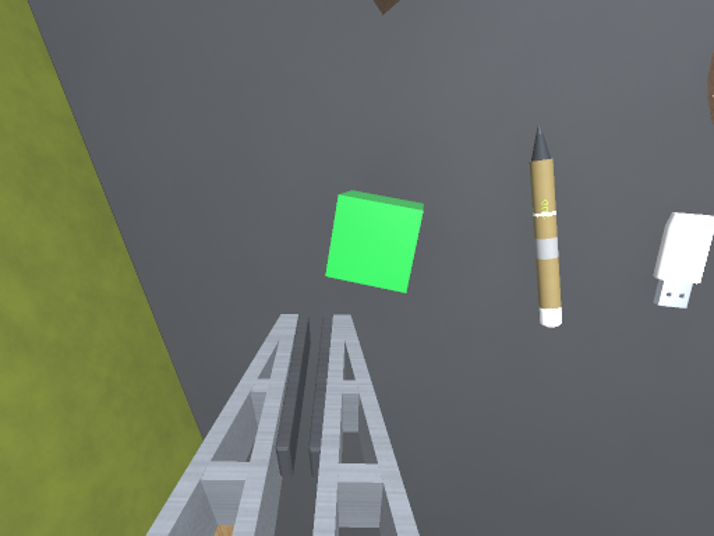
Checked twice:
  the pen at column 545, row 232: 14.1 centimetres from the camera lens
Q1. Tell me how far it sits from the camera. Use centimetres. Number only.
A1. 14.1

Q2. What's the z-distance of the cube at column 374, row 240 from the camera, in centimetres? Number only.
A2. 13.1

